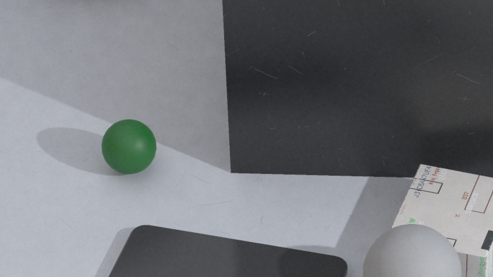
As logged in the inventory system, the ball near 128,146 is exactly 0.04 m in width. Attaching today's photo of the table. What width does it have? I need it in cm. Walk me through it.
True size: about 4.0 cm (given)
Answer: 4.0 cm
